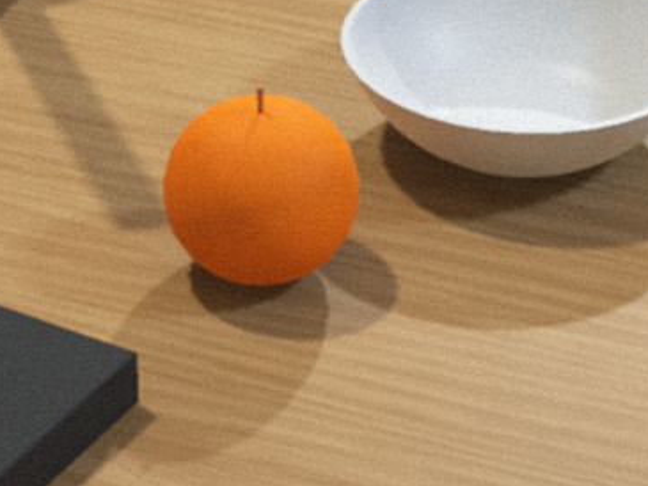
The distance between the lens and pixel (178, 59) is 129 cm.
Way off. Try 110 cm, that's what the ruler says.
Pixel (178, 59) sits 110 cm from the camera.
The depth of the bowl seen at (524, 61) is 108.5 cm.
